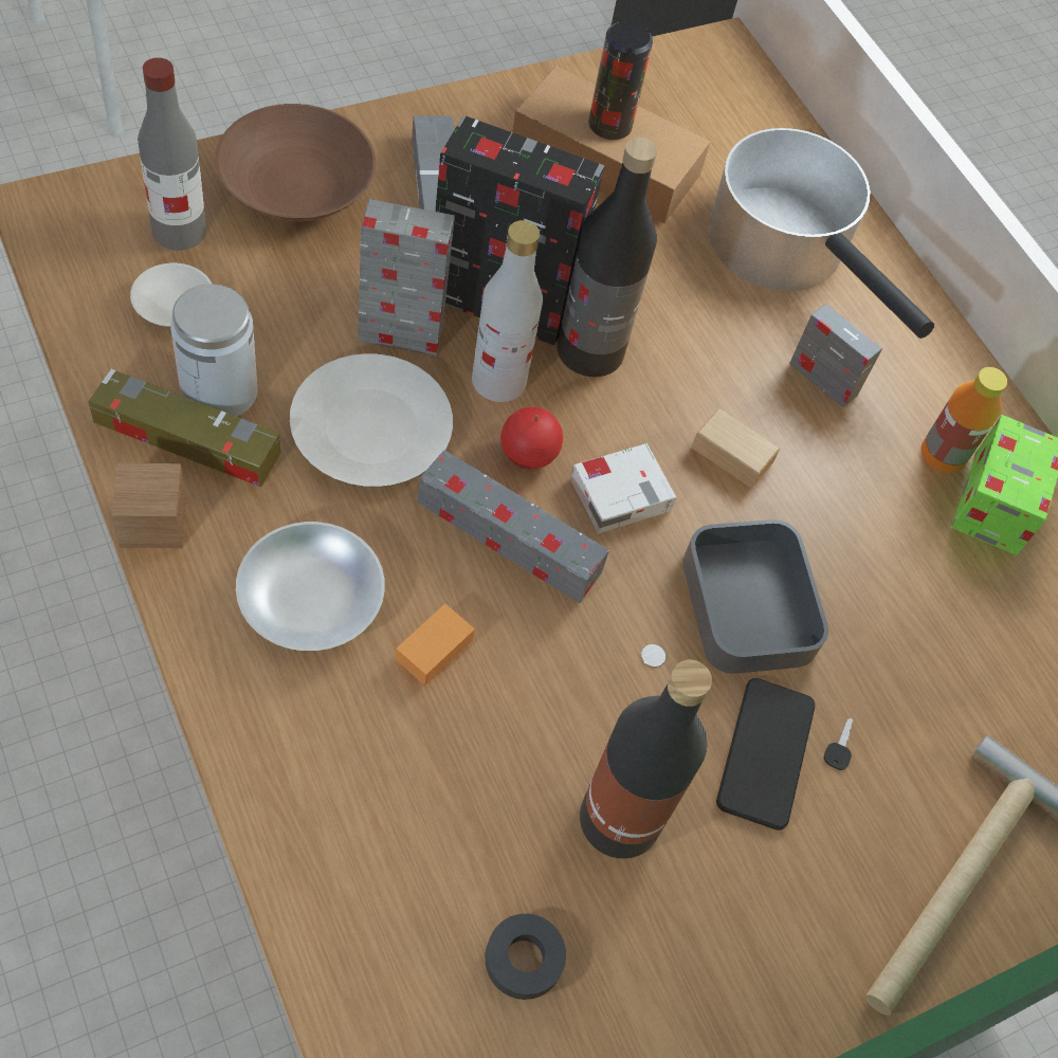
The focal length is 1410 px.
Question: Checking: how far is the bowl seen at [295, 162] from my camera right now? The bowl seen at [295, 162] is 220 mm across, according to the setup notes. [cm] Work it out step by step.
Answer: Real size ≈ 22.0 cm (given)
Edges: (216, 162), (375, 162)
Size in pixels = 375 − 216 = 159 px
Distance from the camera = focal length × real size ÷ size in pixels = 1410 × 22.0 ÷ 159 = 195.1 cm
